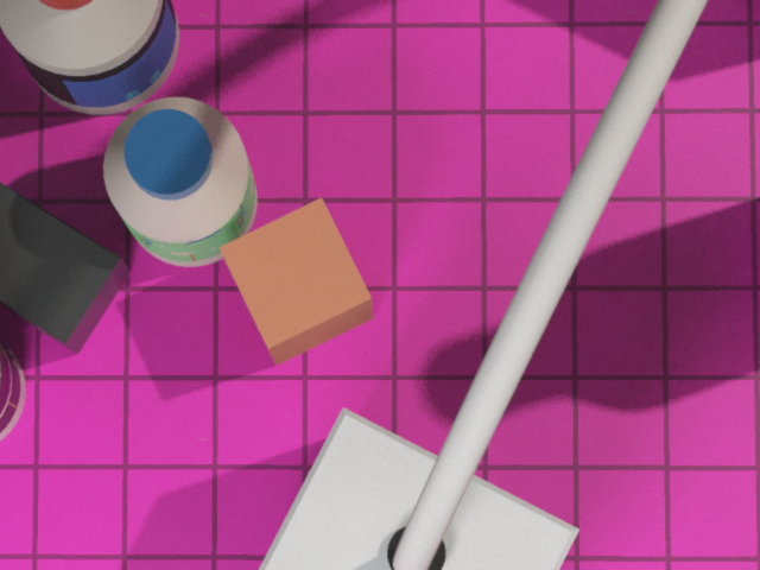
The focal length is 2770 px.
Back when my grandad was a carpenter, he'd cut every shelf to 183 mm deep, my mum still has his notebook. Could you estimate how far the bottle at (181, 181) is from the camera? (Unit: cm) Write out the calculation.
True size ≈ 5.0 cm
Endpoints: (124, 219), (241, 143)
Size in the image = √((241 - 124)² + (219 - 143)²) = 140 px
Distance from the camera = focal length · true size / size in the image = 2770 · 5.0 / 140 = 98.9 cm
